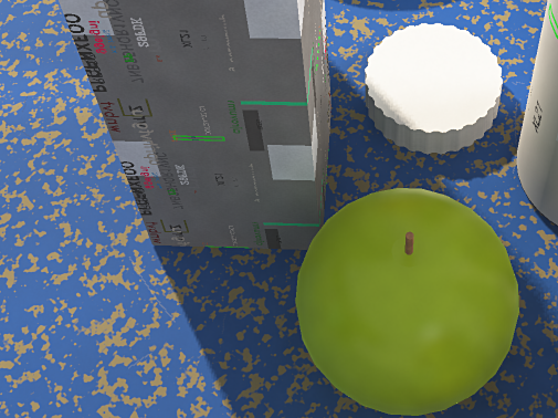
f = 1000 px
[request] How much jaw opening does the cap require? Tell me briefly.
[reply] That'd be about 56 millimeters.
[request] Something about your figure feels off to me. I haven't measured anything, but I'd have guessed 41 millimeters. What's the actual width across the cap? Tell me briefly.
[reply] 56 millimeters wide.
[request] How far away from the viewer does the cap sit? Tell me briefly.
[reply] Maybe 410 millimeters.
